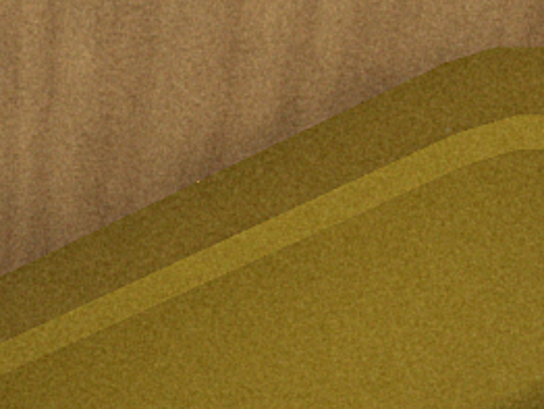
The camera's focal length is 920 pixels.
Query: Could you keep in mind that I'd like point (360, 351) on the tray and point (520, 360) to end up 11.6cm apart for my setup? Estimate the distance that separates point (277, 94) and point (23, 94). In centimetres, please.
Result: ~4.1 centimeters
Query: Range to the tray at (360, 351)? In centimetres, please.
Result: About 17.1 centimeters from the camera.
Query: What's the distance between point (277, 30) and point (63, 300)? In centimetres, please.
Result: They're about 5.3 centimeters apart.
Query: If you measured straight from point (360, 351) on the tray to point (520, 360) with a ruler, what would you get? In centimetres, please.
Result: Estimated: 2.9 centimeters.
